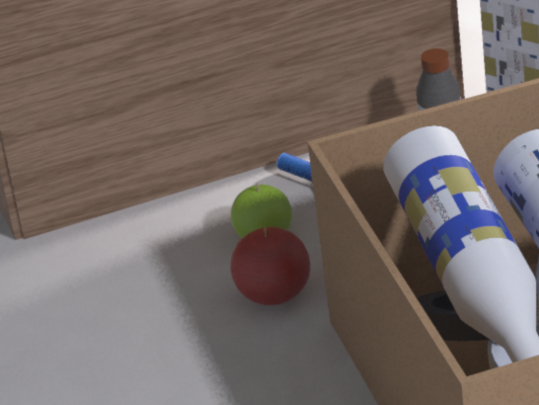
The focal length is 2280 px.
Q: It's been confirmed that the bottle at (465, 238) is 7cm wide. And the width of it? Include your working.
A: True size ≈ 7.0 cm, as given
So the width is 7.0 cm.
